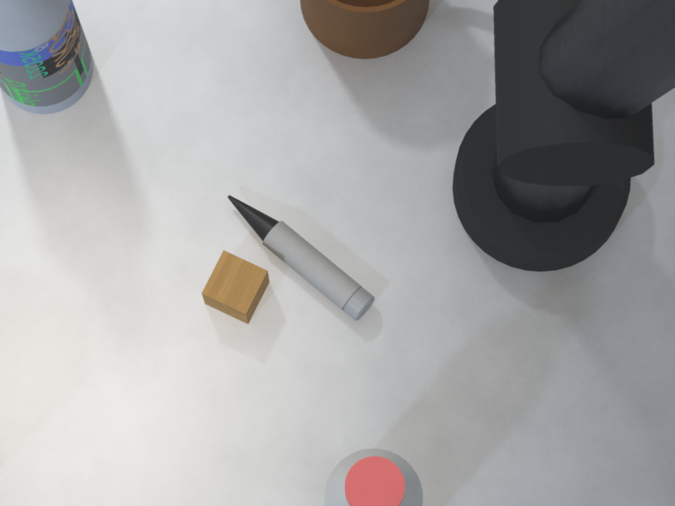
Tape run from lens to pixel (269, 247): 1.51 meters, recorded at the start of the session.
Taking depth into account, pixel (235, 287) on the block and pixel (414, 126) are 0.19 meters apart.
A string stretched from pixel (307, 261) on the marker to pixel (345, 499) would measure 0.24 meters.
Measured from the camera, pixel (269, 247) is 1.51 meters away.
